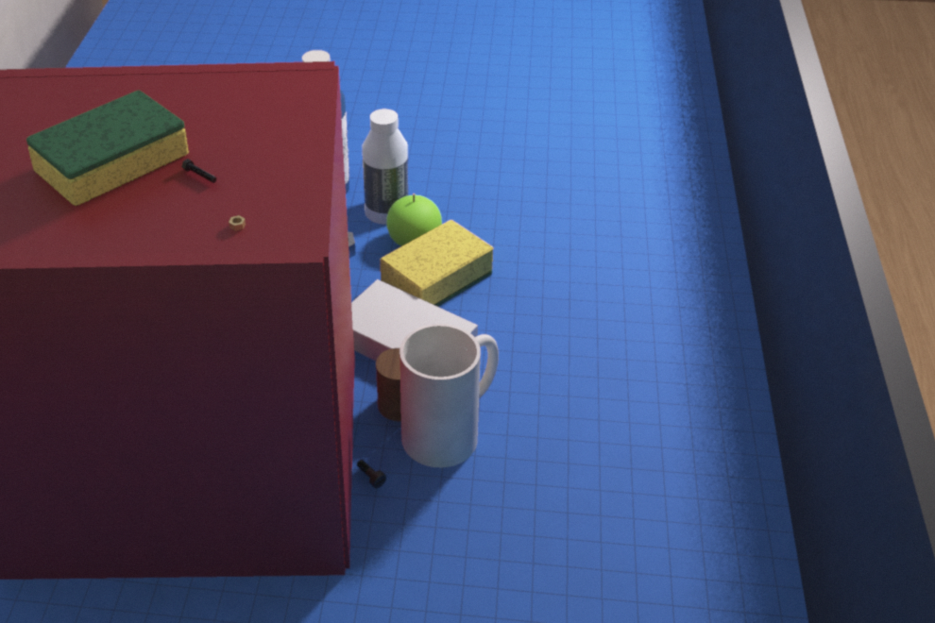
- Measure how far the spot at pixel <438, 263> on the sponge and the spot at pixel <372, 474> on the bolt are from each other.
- About 266 mm.
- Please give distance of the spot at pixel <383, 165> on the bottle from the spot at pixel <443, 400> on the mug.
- It's about 361 mm.
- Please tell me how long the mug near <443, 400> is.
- My estimate is 127 mm.
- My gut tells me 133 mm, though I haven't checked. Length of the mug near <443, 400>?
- Roughly 127 mm at its longest.
